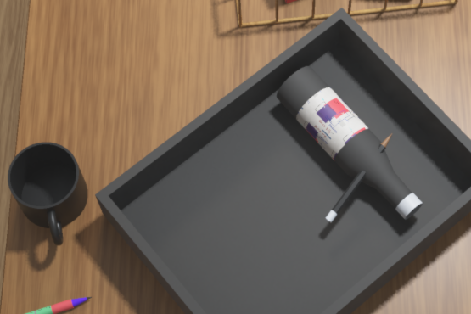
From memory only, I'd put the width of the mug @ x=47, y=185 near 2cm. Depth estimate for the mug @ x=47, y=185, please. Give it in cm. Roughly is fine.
157cm

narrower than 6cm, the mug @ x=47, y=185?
no

